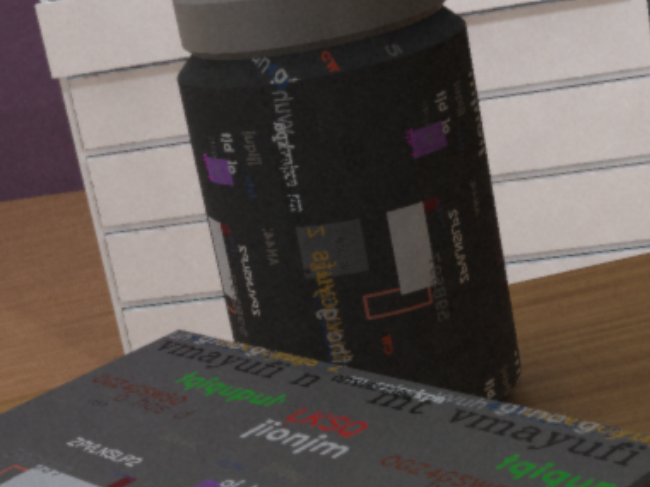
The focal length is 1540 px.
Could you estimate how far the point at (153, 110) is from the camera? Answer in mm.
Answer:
2152mm
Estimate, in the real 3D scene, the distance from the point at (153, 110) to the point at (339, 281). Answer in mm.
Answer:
1840mm
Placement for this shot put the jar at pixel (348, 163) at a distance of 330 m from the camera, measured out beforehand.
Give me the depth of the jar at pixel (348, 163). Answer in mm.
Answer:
I think there's been a mix-up: it looks like 330mm, not 330 m.
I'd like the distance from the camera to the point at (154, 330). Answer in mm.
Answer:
2262mm
